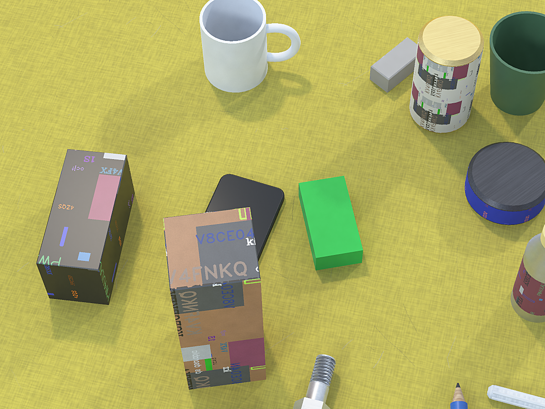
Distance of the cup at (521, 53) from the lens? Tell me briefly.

It's roughly 1303 mm from the lens.

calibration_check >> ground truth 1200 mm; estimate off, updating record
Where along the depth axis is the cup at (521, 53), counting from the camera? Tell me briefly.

1200 mm, as you mentioned.

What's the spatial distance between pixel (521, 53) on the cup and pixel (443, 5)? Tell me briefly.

It comes to 118 mm.

